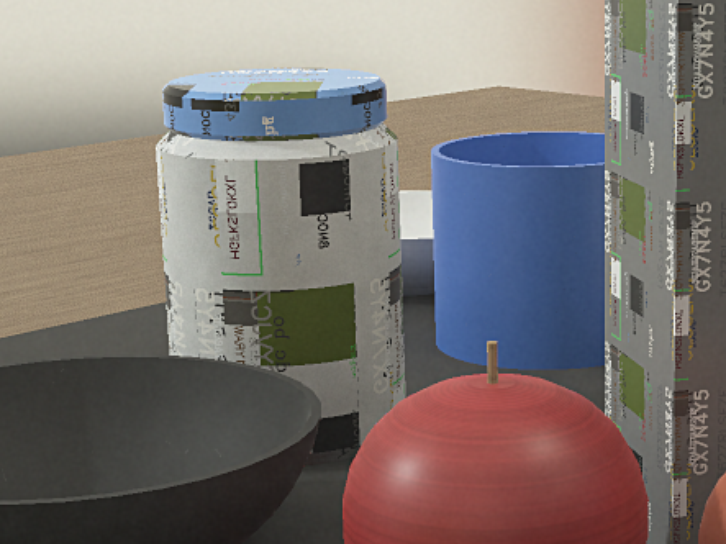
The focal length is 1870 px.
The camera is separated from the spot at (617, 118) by 514 mm.
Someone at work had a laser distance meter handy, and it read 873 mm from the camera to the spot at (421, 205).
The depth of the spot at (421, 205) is 873 mm.
